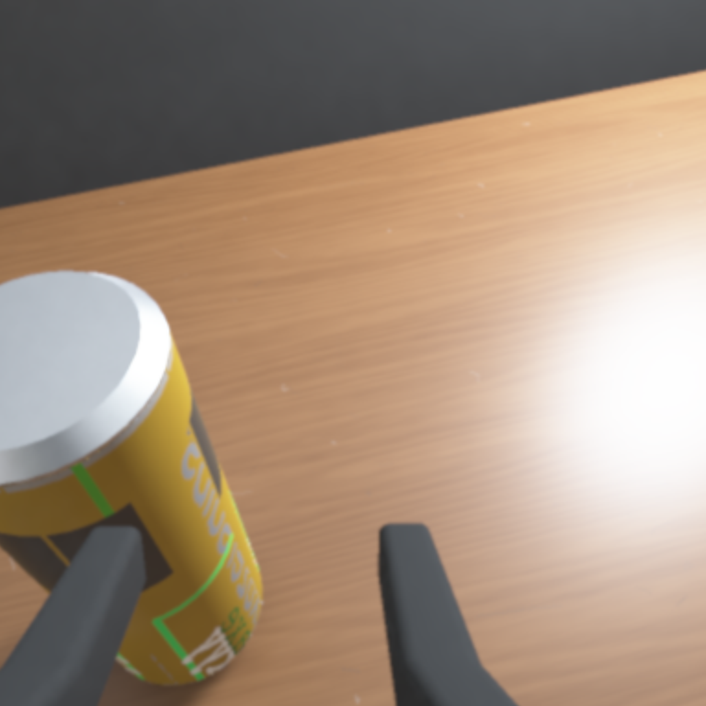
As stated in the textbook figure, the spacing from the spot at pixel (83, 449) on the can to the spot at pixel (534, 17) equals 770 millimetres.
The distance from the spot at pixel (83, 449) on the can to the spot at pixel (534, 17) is 770 millimetres.
